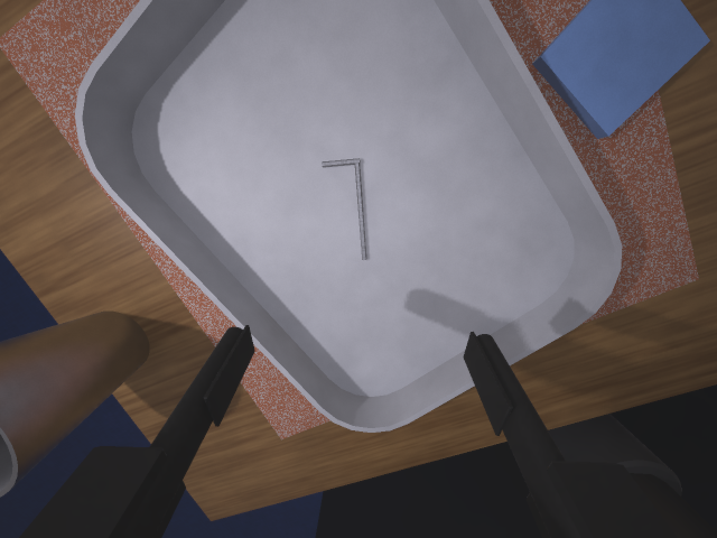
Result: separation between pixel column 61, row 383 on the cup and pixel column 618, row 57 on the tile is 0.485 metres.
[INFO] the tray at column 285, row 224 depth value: 0.247 metres
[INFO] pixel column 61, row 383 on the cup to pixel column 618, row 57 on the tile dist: 0.485 metres
